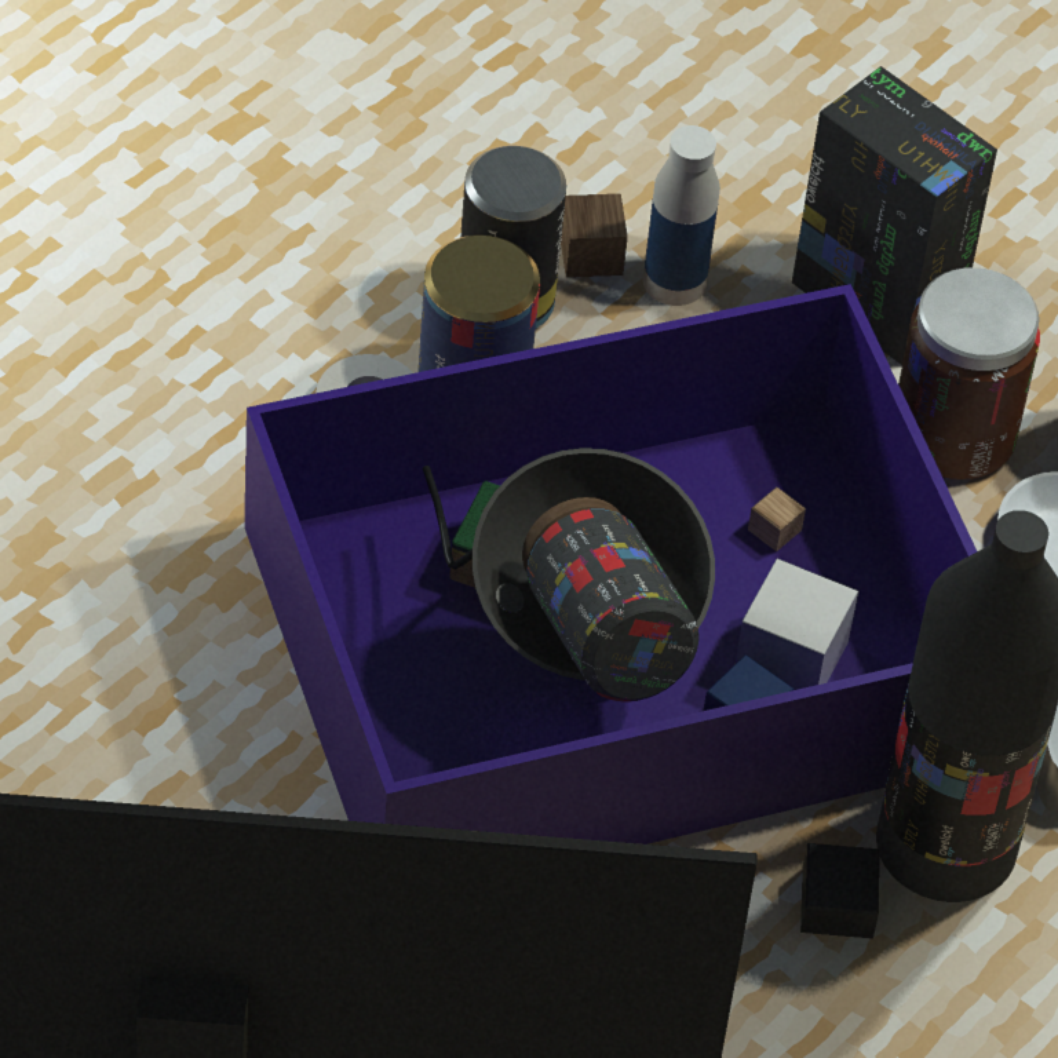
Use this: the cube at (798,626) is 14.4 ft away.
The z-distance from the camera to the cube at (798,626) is 14.4 ft.
